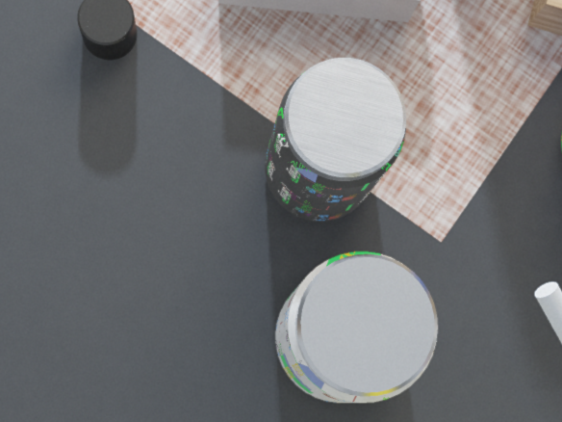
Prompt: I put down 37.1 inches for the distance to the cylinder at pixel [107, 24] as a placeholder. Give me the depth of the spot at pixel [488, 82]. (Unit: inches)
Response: Estimated at 32.6 inches.

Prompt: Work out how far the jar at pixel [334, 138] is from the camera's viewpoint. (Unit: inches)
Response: Maybe 26 inches.

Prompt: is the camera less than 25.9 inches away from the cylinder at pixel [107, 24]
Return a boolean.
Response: false

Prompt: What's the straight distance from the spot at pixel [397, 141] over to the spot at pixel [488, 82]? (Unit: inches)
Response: approx 7.4 inches

